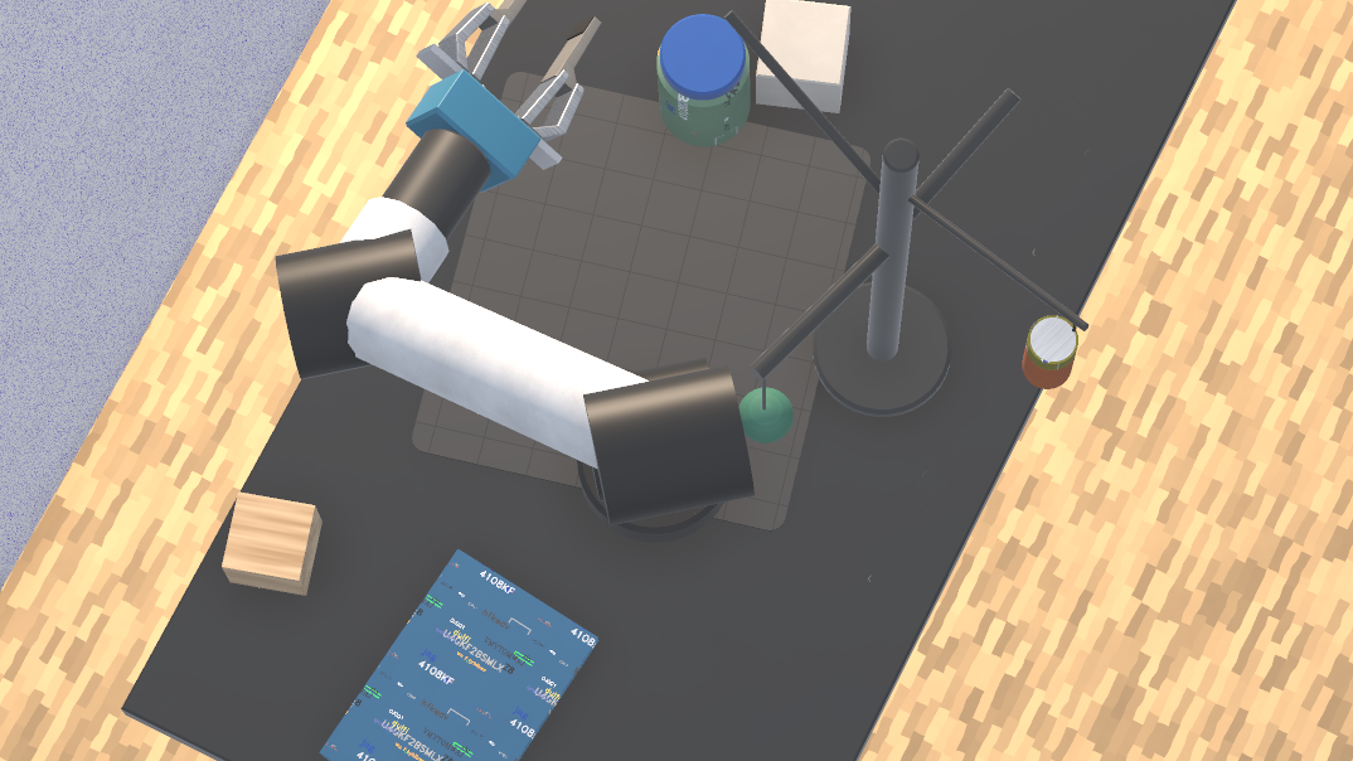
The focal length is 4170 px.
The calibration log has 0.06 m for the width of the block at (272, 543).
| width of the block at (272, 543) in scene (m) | 0.06 |
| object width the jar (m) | 0.06 |
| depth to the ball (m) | 2.73 |
